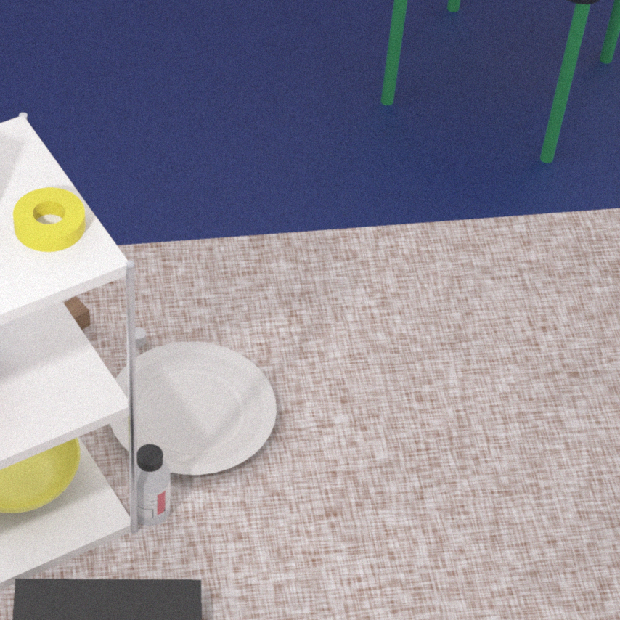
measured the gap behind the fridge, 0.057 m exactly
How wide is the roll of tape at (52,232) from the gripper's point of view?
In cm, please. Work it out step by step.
Distance from the camera ≈ 167.2 cm
Endpoints: (13, 219), (85, 219)
Size in pixels = 85 - 13 = 72 px
Focal length ≈ 1710 px
True size = distance from the camera × size in pixels / focal length = 167.2 × 72 / 1710 = 7.0 cm
